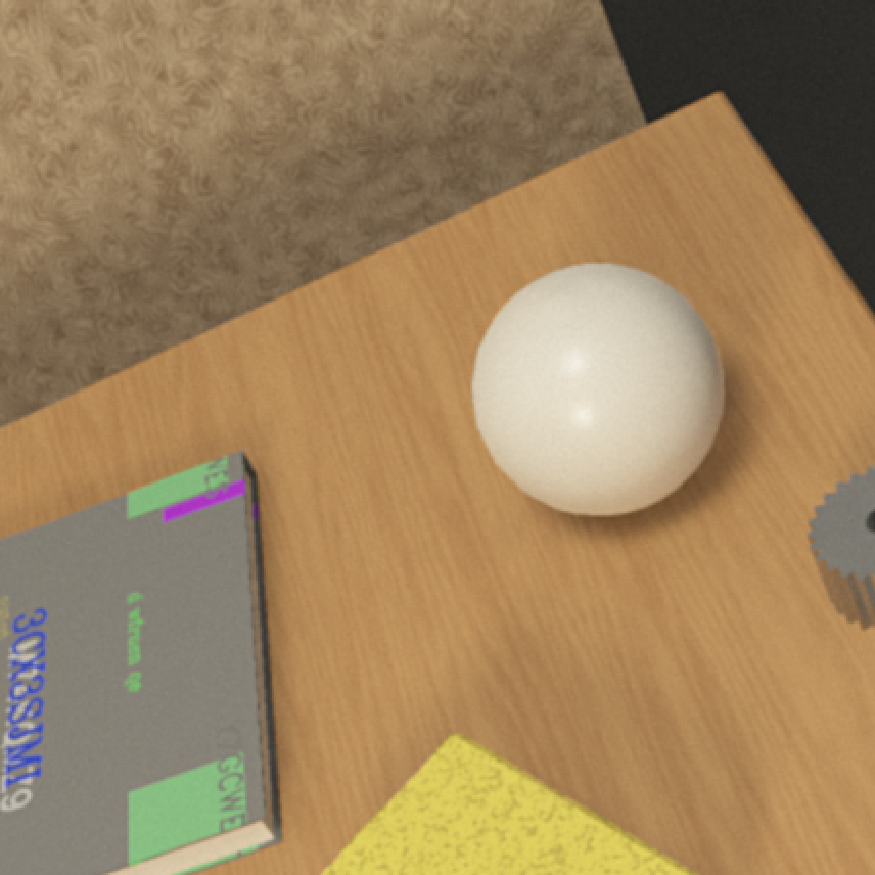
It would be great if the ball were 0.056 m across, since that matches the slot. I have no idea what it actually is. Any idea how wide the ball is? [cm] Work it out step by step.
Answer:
Distance from the camera ≈ 56.6 cm
Opposite edges: (473, 389), (722, 389)
Span in pixels = 722 - 473 = 249 px
Focal length ≈ 2190 px
Physical span = distance from the camera × span in pixels / focal length = 56.6 × 249 / 2190 = 6.4 cm
